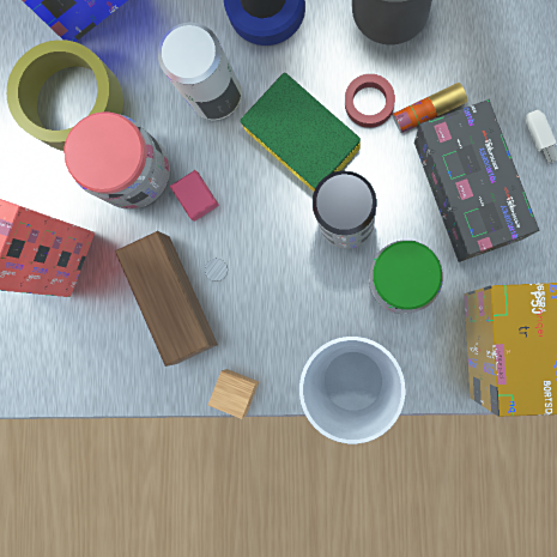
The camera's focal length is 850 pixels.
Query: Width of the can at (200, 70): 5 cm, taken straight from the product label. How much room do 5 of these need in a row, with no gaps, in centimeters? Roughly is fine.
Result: 25 cm
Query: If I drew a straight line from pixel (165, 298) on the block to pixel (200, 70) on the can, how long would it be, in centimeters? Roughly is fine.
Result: Around 21 cm
